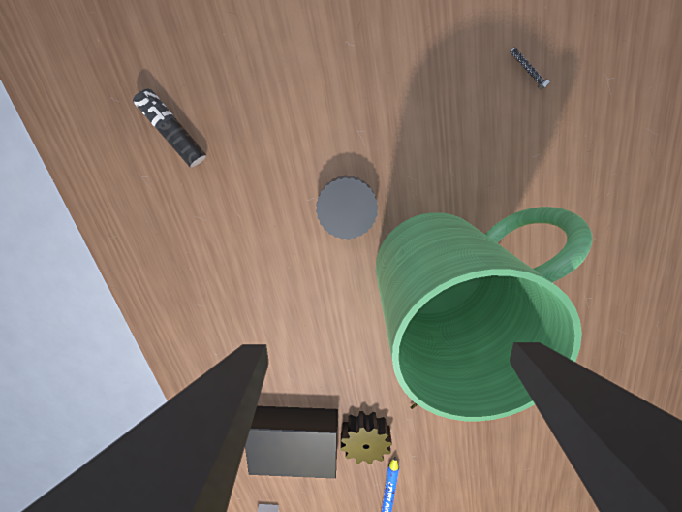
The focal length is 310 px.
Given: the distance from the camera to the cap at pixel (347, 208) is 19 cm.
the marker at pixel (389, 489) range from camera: 28.9 cm
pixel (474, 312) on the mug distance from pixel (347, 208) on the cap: 11 cm
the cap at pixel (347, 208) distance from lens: 19 cm
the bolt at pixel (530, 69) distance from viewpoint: 16.9 cm
